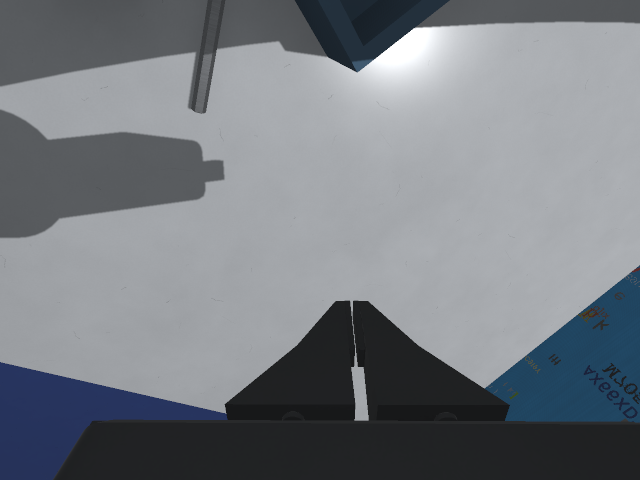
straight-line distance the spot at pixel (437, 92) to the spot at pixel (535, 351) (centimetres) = 43.5
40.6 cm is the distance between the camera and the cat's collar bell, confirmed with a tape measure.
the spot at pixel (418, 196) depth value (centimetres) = 25.2
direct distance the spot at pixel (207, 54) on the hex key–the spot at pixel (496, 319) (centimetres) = 33.2
